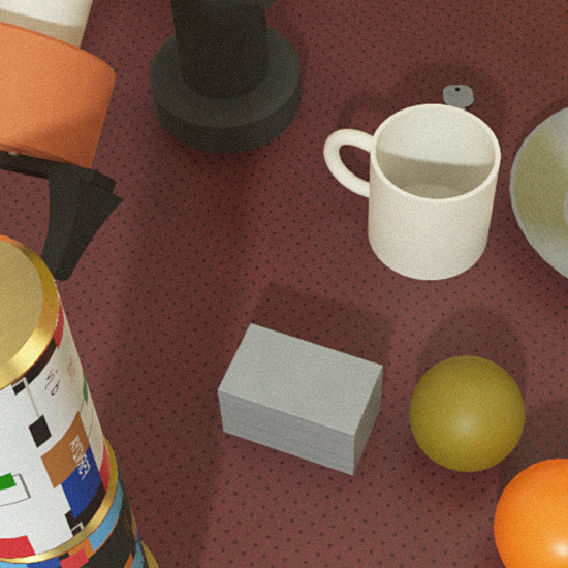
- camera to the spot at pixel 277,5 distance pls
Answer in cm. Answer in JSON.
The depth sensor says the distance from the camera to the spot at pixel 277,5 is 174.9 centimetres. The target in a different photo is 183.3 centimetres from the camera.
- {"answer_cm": 174.9}
